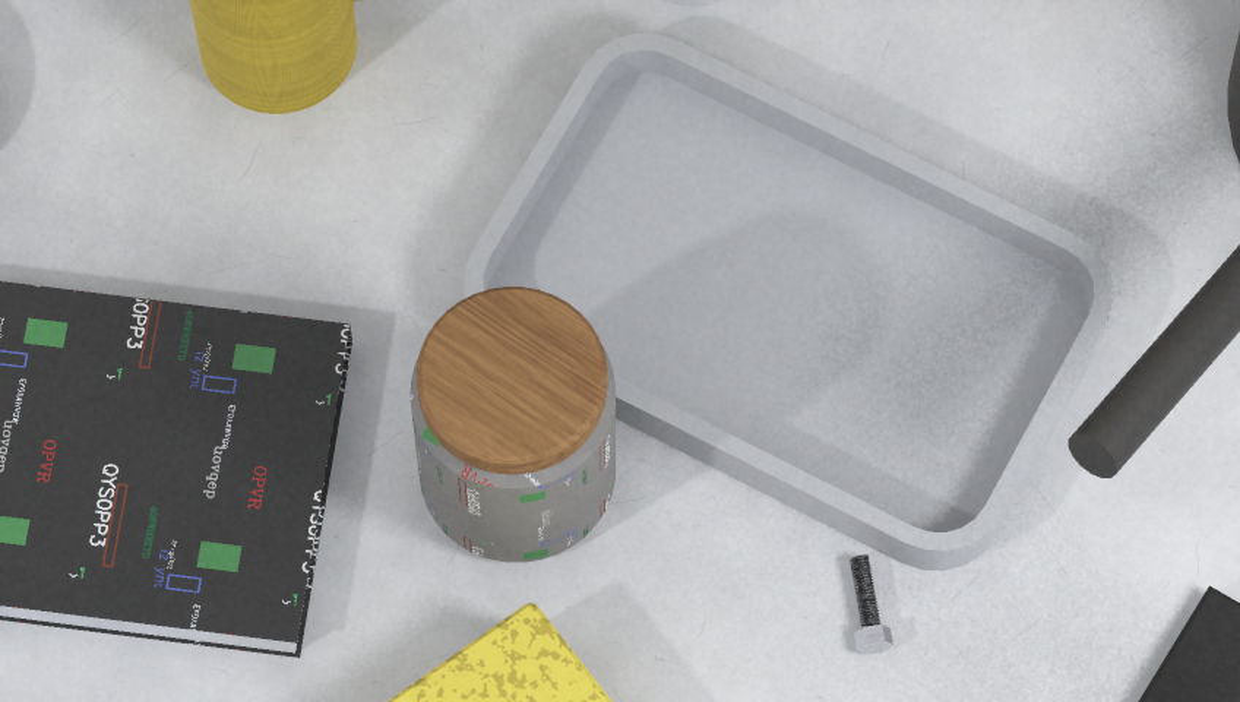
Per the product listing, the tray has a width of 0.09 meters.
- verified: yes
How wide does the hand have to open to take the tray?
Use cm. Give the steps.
Real size = 9.0 cm, as given
There's nothing to calculate: the width is 9.0 cm.
